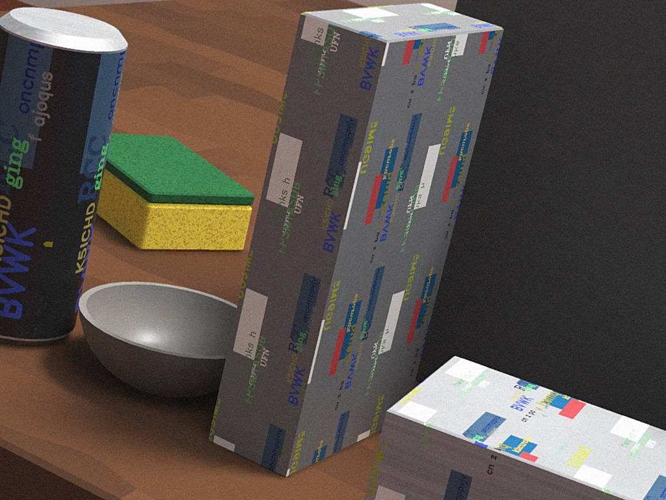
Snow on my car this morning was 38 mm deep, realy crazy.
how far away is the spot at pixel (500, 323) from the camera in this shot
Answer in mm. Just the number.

757

